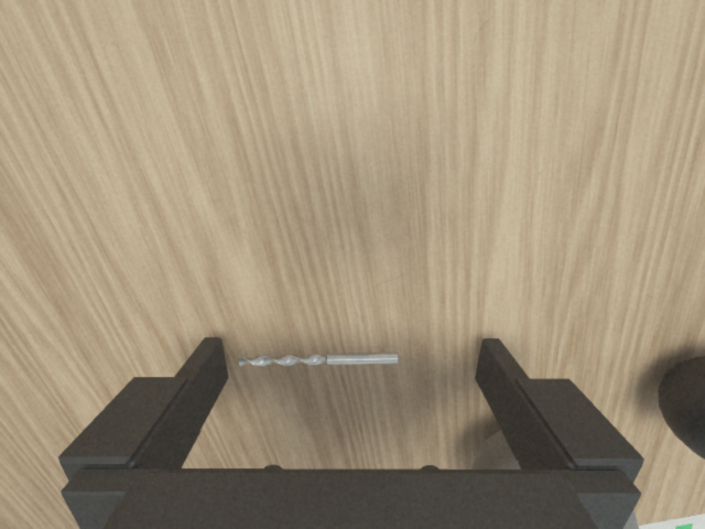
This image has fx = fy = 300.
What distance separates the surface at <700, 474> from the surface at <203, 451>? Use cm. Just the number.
26
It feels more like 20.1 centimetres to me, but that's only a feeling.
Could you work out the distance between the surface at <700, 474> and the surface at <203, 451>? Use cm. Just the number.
26
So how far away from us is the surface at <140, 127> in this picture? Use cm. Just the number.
9.5
